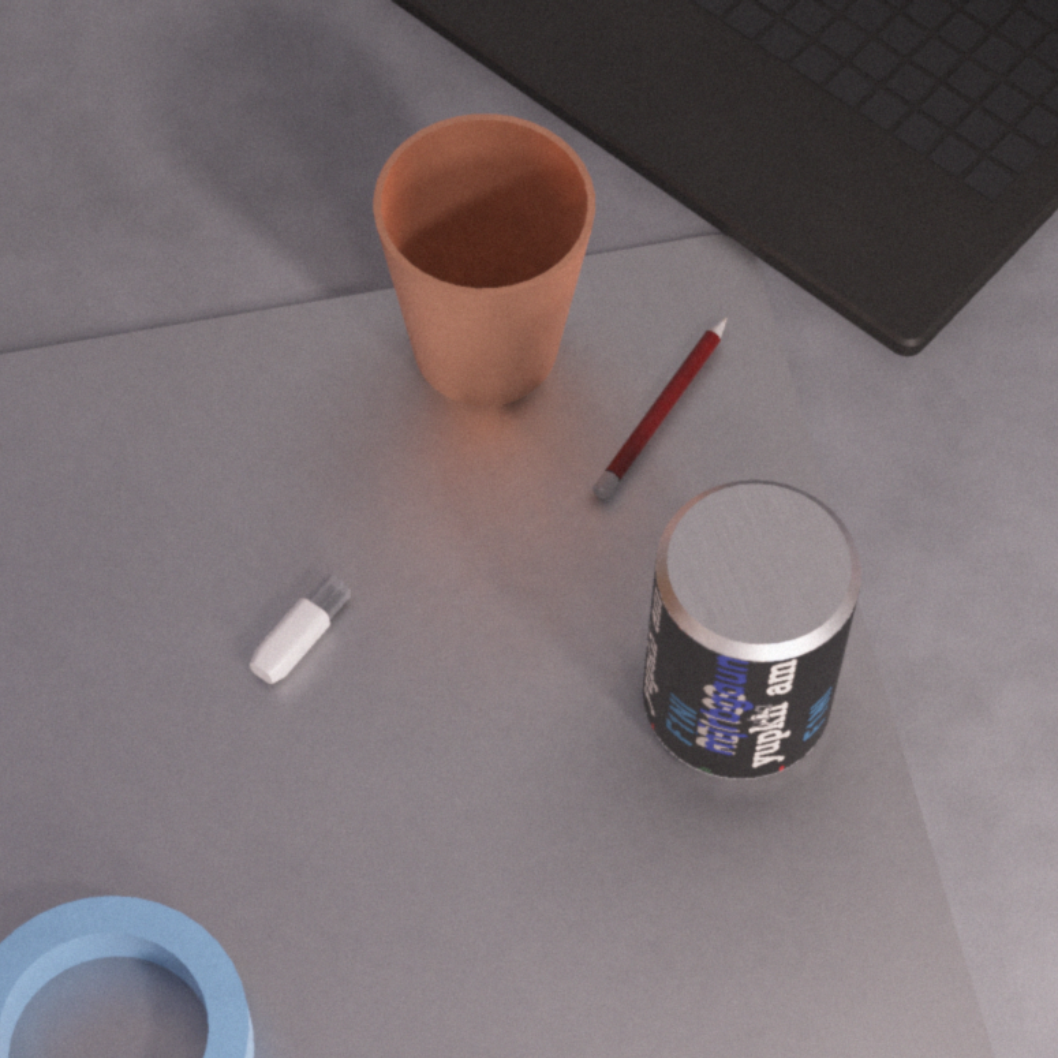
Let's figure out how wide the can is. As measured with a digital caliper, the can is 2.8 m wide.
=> 2.8 m can't be right. It looks like about 2.8 in.
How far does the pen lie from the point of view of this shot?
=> Around 45.7 in
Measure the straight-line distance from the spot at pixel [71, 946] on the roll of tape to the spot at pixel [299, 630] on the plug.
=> Around 6.1 in
